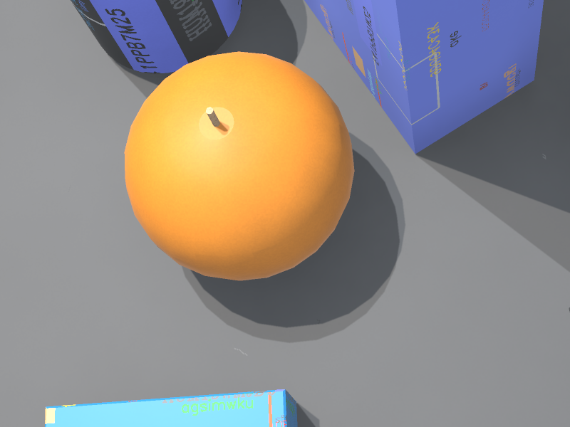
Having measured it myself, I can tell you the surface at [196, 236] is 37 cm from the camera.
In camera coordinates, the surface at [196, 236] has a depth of 37 cm.
